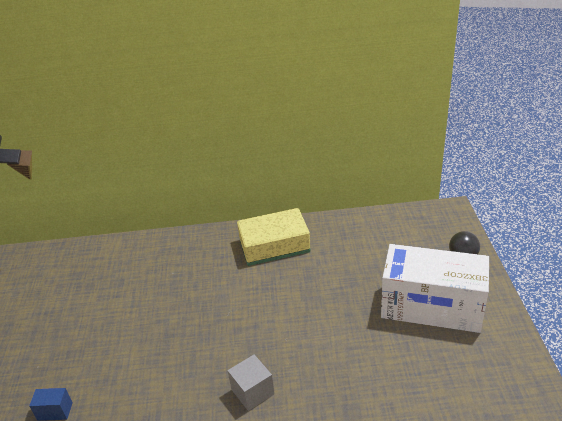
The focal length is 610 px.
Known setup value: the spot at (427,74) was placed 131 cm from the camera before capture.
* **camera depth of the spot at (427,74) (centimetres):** 131
